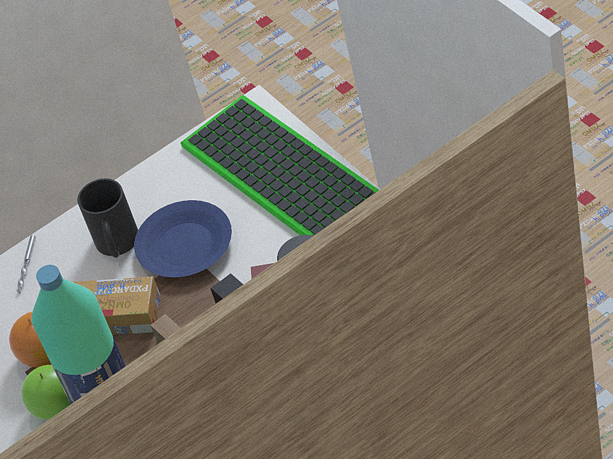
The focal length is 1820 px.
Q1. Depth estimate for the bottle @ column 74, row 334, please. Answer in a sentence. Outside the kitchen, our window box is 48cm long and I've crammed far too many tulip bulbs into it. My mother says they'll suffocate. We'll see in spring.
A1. The bottle @ column 74, row 334 has a depth from the camera of 231cm.

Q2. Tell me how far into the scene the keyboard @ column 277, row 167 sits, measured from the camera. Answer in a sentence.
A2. The z-distance from the camera to the keyboard @ column 277, row 167 is 273cm.

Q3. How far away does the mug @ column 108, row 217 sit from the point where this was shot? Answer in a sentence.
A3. Along the camera's viewing axis, the mug @ column 108, row 217 is 263cm out.

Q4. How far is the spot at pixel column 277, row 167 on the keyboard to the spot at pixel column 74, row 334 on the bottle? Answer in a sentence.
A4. The spot at pixel column 277, row 167 on the keyboard and the spot at pixel column 74, row 334 on the bottle are 54cm apart.

